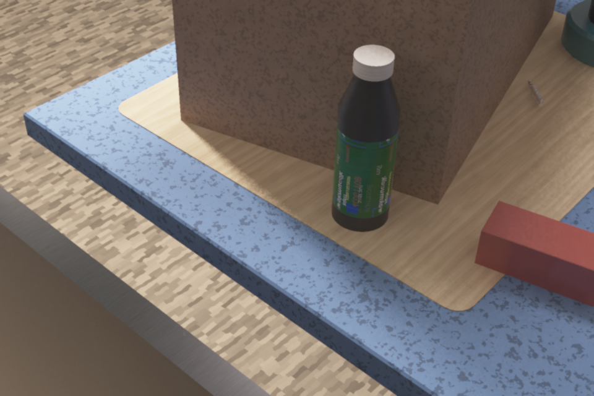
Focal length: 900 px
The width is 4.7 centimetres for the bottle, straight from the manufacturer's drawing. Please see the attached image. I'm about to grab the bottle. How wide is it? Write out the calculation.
Physical span = 4.7 cm (as stated)
Answer: 4.7 cm
